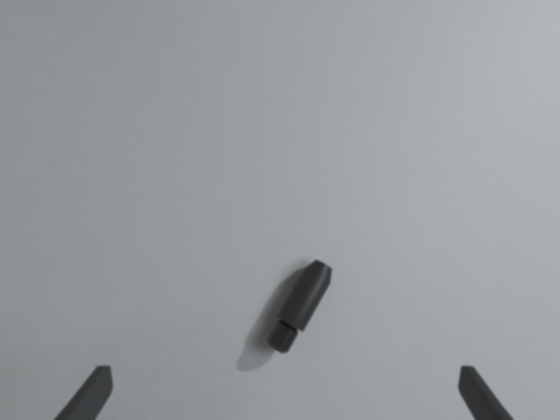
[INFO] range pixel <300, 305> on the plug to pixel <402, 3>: 0.2 m
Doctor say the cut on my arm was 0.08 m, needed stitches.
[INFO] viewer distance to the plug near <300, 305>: 0.19 m
